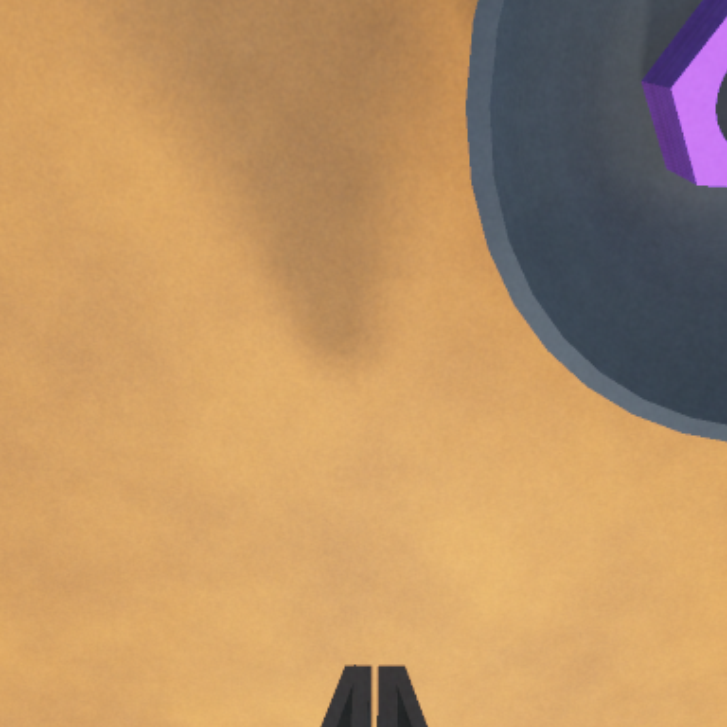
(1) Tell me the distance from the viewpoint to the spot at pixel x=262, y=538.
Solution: ~6.3 inches.
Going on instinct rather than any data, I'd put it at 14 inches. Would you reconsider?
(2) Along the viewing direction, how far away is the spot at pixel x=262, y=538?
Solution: ~6.3 inches.
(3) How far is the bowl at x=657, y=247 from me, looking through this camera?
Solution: ~4.6 inches.
